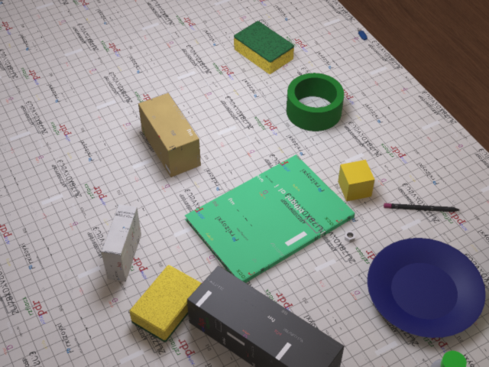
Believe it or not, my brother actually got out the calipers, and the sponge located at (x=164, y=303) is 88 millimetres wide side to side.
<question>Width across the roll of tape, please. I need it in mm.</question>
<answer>123 millimetres</answer>
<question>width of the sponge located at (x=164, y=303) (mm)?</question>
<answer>88 millimetres</answer>
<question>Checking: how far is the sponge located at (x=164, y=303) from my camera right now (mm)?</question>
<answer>1479 millimetres</answer>
